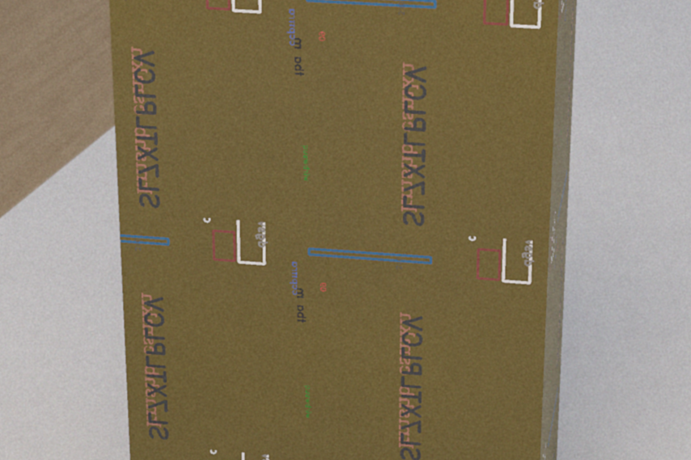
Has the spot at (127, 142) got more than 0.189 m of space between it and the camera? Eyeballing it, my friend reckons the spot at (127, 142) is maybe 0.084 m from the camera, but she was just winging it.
yes

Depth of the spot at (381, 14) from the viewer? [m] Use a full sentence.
The spot at (381, 14) sits 0.477 m from the camera.

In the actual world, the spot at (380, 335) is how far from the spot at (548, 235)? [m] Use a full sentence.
Measured point to point, the spot at (380, 335) and the spot at (548, 235) are 0.046 m apart.

